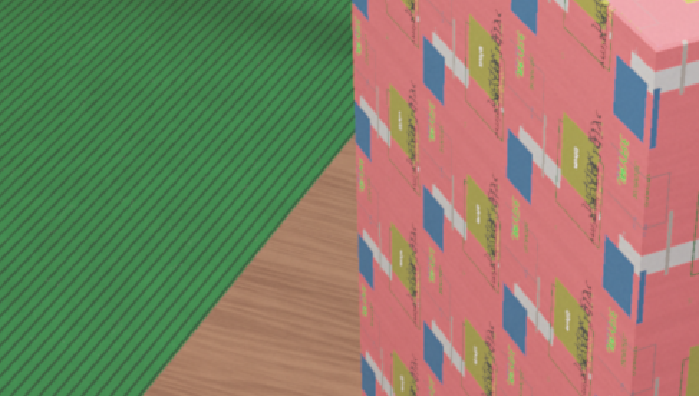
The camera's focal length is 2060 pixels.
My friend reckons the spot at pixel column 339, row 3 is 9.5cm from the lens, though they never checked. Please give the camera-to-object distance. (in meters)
About 2.767 m
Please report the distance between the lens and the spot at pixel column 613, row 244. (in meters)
About 0.557 m
